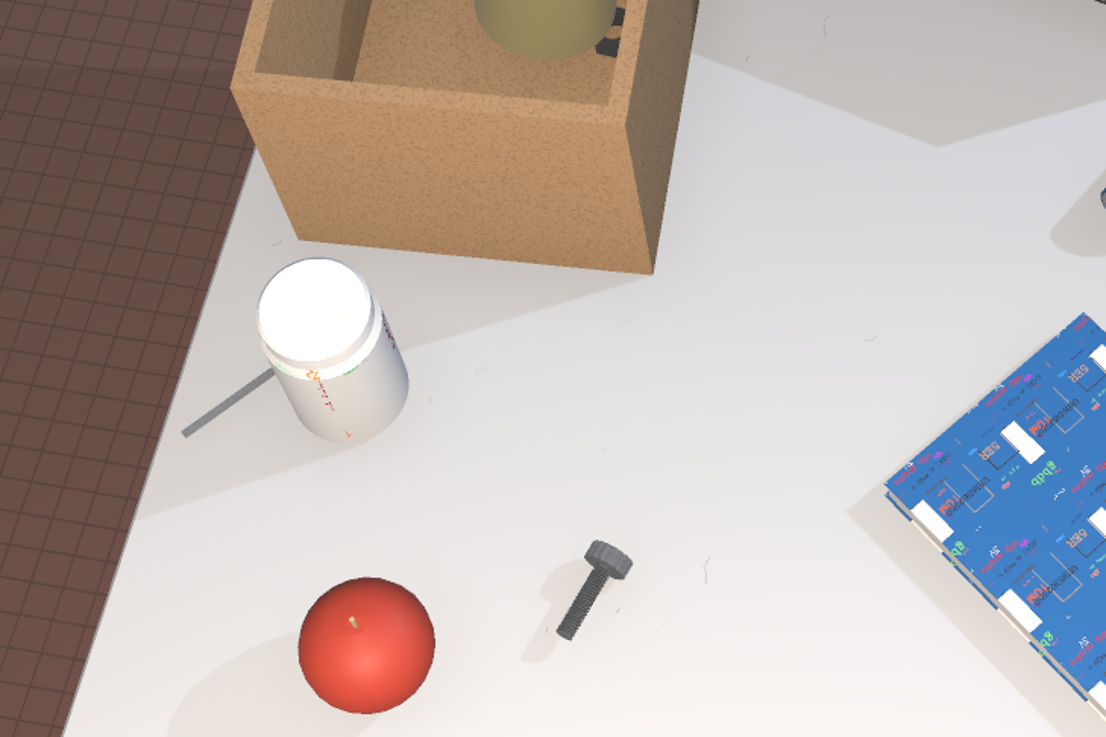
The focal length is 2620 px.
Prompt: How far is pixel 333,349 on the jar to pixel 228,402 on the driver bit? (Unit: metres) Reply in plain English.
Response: 0.13m

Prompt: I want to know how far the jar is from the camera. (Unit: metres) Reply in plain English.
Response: Somewhere near 1.31m.

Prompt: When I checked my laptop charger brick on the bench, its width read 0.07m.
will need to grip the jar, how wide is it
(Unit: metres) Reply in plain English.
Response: Approximately 0.06m.

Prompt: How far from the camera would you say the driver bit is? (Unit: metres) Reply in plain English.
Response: It's 1.41m away.

